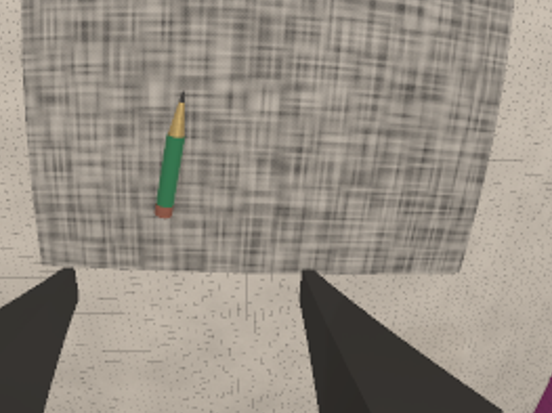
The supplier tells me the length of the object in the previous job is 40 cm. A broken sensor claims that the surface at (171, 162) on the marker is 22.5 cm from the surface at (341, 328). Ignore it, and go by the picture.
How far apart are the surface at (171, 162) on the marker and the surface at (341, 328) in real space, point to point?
29.6 cm
